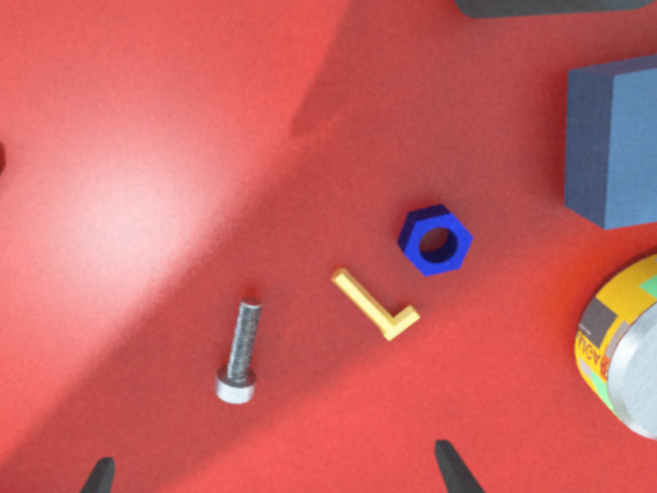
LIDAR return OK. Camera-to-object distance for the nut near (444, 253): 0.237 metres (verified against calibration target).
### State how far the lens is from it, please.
0.237 metres

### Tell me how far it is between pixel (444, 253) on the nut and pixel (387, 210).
0.031 metres

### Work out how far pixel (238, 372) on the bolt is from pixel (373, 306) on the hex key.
0.069 metres

